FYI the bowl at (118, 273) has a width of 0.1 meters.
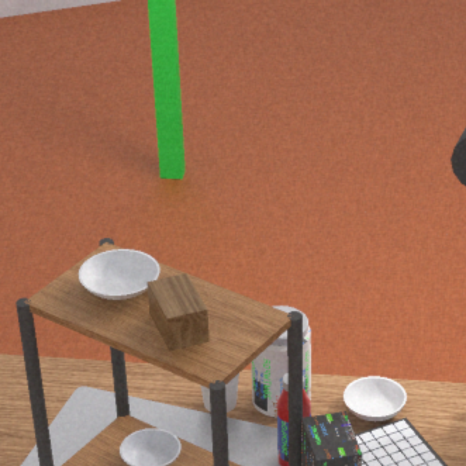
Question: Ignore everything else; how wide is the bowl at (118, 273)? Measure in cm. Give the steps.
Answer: True size ≈ 10.0 cm (as stated)
Answer: 10.0 cm
